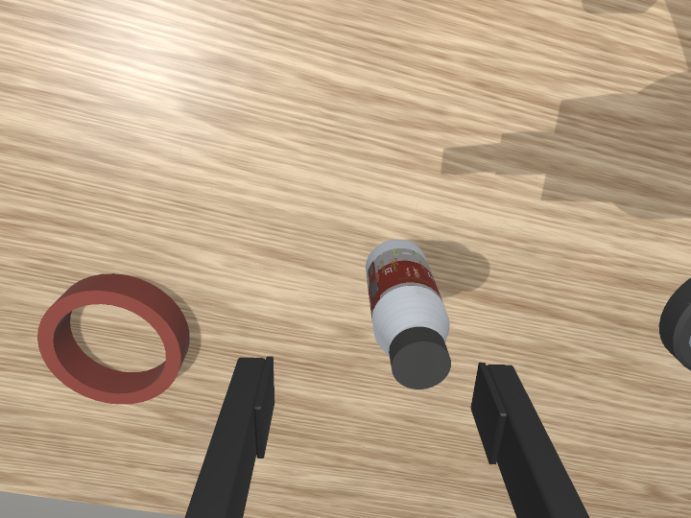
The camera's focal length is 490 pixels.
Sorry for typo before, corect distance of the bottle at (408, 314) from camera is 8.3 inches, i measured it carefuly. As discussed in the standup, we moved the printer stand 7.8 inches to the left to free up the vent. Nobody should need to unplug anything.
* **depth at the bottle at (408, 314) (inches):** 8.3
